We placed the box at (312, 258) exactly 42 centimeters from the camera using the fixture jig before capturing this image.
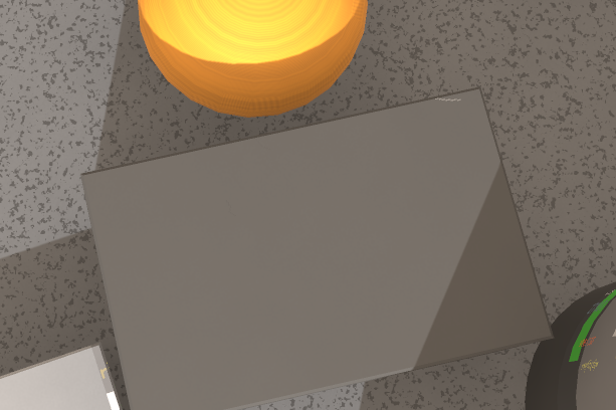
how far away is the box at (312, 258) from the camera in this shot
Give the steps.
Distance from the camera ≈ 42.0 cm (as stated)
No estimate is needed, so the answer is 42.0 cm.
